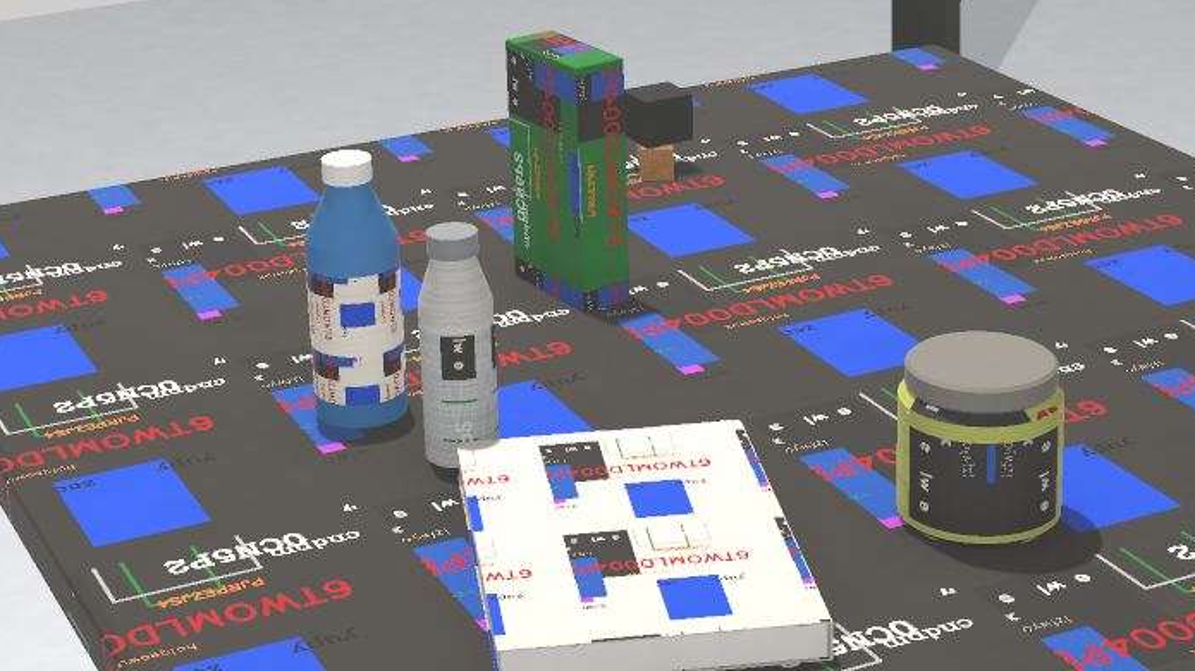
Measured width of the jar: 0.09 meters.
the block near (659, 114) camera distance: 2.05 meters
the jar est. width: 0.09 meters
